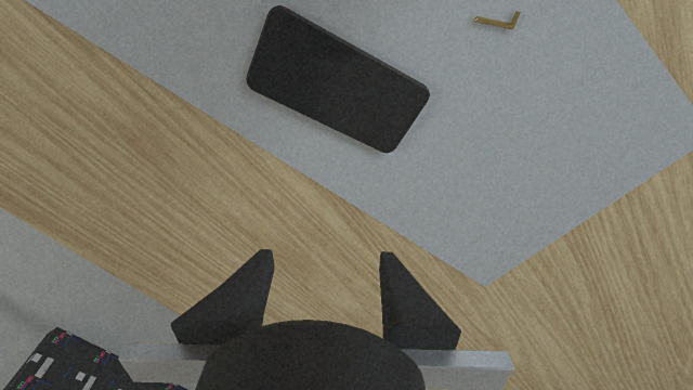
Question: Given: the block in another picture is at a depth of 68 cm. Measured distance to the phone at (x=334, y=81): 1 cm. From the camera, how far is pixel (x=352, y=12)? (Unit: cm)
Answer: 27.8 cm

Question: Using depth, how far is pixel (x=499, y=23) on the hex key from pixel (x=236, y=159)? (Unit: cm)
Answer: 27.4 cm

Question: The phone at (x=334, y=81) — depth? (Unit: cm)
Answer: 1 cm can't be right. It looks like about 30.2 cm.

